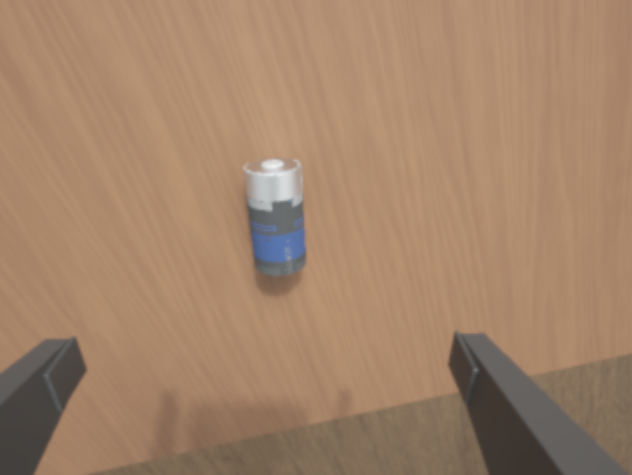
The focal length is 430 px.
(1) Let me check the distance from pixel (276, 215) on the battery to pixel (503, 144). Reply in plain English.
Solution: The distance is about 11.2cm.
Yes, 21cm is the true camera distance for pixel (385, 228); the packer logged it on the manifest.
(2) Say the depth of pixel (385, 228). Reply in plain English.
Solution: According to the information above, 21cm.
